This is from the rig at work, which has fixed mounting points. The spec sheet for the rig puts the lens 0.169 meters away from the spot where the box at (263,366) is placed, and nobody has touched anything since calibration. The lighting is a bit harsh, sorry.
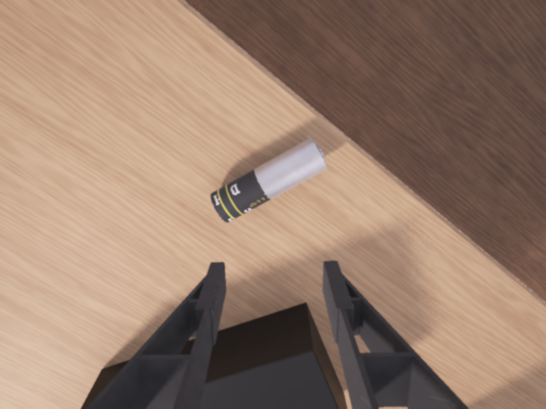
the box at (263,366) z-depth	0.169 meters
